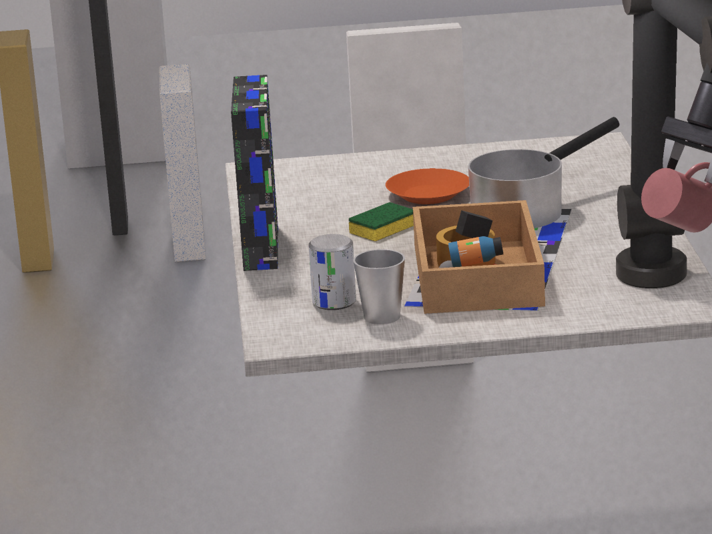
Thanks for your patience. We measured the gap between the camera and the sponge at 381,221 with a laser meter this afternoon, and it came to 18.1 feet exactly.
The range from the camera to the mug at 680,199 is 15.2 feet.
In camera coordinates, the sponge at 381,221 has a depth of 18.1 feet.
